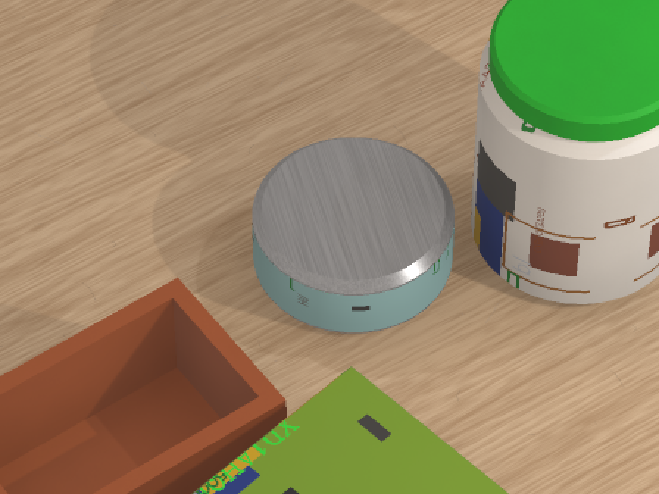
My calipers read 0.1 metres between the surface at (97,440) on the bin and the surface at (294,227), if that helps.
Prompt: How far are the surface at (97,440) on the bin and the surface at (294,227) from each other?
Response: 0.1 metres

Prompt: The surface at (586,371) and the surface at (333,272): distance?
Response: 0.09 metres

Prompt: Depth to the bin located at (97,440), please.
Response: 1.08 metres

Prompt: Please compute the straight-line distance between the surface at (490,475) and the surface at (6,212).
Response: 0.2 metres

